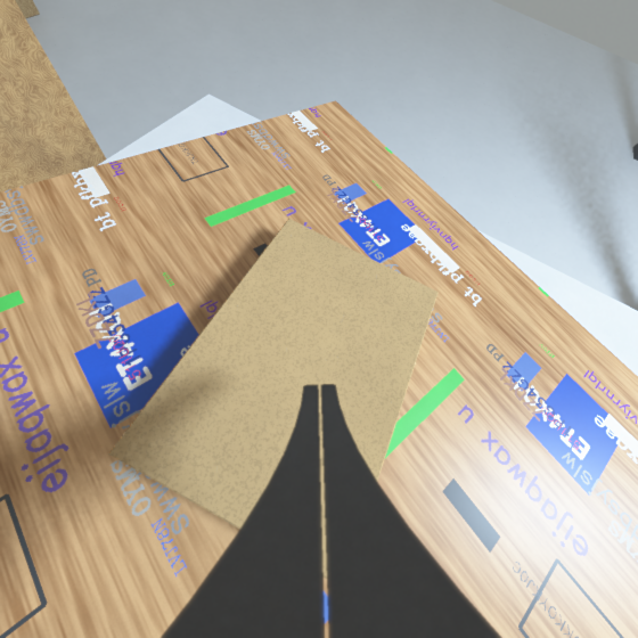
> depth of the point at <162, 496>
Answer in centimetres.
13.8 centimeters.
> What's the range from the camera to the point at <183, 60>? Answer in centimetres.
150.4 centimeters.
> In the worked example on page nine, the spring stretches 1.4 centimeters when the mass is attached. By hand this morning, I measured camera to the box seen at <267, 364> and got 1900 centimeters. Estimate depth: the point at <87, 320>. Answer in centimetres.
16.8 centimeters.
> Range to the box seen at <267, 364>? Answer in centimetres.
It looks closer to 15.3 centimeters, so I'd double-check that 1900 centimeters.
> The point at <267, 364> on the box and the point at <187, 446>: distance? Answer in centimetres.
5.4 centimeters.
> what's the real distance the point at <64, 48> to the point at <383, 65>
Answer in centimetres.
182.3 centimeters.
